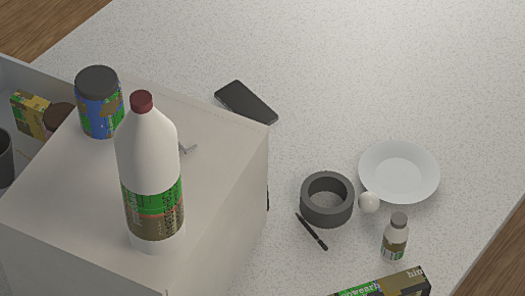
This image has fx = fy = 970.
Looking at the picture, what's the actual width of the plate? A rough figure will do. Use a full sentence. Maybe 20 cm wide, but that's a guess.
In reality, the plate is 16 cm wide.
